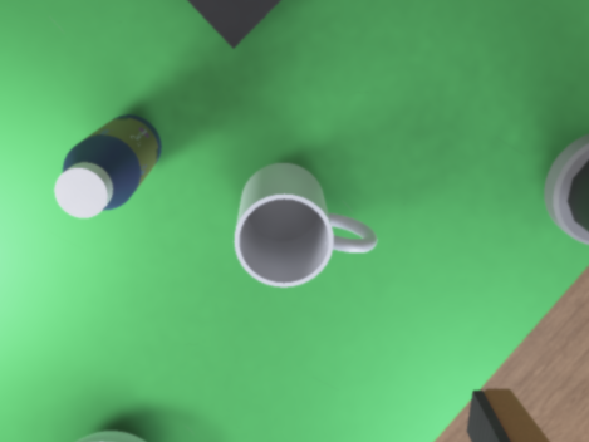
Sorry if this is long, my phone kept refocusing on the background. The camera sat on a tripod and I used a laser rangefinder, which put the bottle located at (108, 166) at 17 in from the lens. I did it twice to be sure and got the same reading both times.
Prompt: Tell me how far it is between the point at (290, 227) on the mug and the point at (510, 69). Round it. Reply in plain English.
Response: As the crow flies, the point at (290, 227) on the mug to the point at (510, 69) is 9 in.

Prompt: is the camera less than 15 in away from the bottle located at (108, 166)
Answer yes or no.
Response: no

